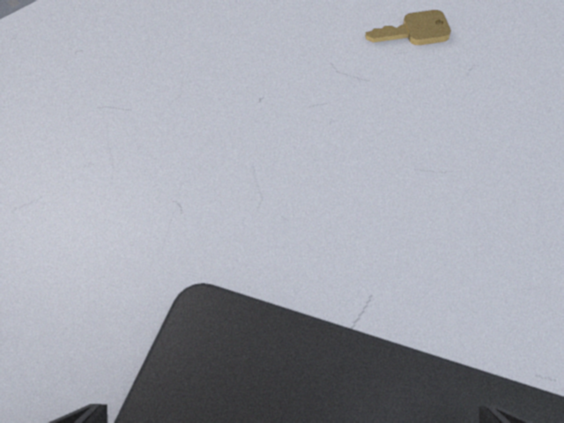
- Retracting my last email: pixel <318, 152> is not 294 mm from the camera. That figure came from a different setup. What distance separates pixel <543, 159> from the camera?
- About 222 mm
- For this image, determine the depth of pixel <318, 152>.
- About 233 mm
